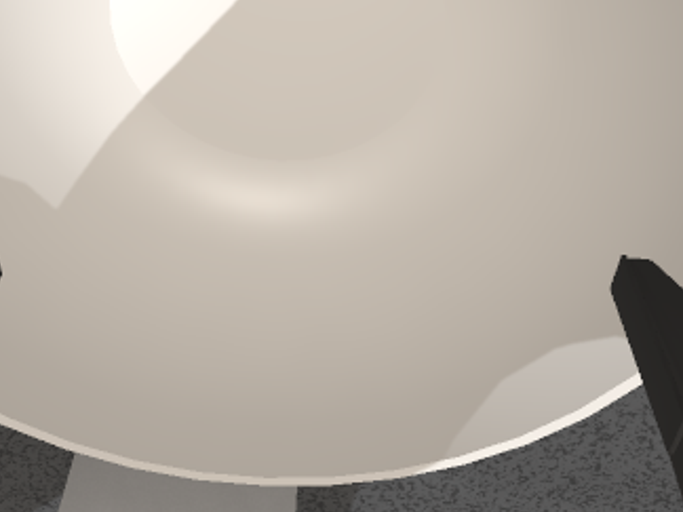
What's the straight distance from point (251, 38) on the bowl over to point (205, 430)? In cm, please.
8.2 cm
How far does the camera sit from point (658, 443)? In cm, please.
26.4 cm
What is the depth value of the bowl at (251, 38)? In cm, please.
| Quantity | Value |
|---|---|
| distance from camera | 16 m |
16 m can't be right. It looks like about 16.2 cm.
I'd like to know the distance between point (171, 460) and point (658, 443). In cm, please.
15.5 cm
